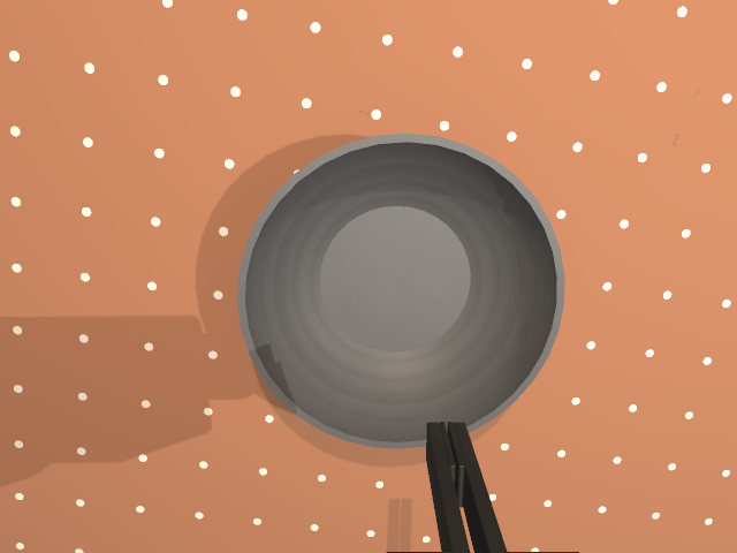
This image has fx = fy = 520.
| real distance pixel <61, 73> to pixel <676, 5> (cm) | 25 |
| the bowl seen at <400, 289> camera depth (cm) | 23.2 |
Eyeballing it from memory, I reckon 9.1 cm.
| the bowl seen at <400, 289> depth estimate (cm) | 23.2 |
